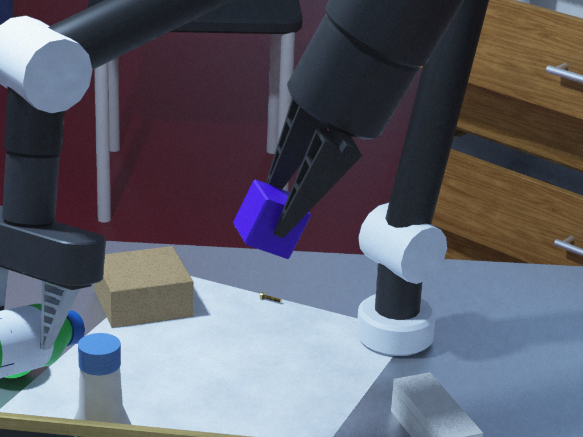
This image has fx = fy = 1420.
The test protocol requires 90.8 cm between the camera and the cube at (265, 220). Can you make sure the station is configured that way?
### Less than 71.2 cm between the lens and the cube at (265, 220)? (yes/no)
no

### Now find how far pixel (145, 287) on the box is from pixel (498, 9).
roughly 82.5 cm

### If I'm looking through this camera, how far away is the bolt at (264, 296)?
roughly 154 cm

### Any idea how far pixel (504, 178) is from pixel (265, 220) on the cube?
roughly 140 cm

